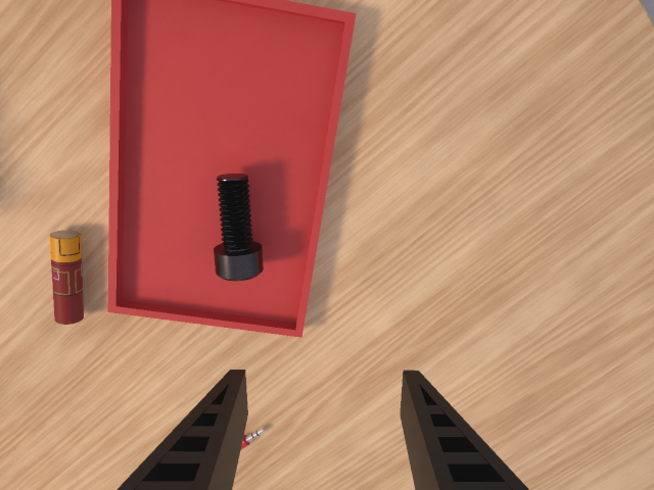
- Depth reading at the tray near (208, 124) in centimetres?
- 22.7 cm
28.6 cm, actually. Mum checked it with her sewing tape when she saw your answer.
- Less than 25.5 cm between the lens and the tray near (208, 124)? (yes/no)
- No
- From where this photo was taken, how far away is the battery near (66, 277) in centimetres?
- 30.3 cm
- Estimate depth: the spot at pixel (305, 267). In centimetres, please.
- 32 cm
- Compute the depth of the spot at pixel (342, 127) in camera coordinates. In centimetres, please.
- 29.2 cm
